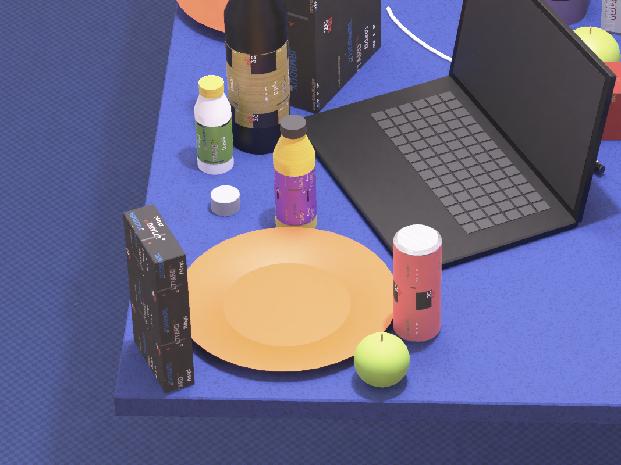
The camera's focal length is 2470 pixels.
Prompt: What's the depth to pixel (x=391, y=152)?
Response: 3.02 metres

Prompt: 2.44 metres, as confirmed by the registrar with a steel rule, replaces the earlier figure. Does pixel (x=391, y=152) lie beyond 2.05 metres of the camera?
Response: yes

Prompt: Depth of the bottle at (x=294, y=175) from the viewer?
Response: 2.31 metres

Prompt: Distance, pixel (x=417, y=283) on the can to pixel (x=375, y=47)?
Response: 0.47 metres

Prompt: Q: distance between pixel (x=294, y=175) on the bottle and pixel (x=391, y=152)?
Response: 0.16 metres

